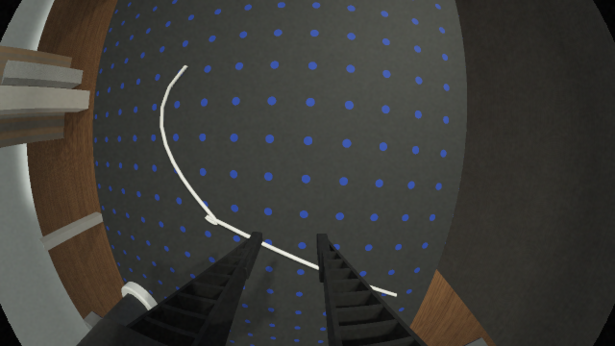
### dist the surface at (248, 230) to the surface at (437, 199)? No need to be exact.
Approx. 8 inches.

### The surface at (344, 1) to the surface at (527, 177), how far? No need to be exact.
Approx. 20 inches.

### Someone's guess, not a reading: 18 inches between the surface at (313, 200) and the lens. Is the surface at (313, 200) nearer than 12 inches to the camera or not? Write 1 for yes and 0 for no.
1

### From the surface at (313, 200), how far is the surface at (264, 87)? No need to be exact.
Approx. 5 inches.

